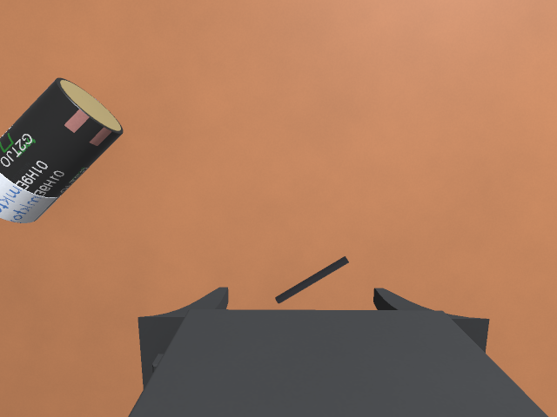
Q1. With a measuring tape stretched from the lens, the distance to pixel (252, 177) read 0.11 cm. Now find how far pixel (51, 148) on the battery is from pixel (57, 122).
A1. Roughly 1.2 cm.

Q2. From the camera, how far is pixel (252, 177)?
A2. 0.11 cm can't be right. It looks like about 17.3 cm.

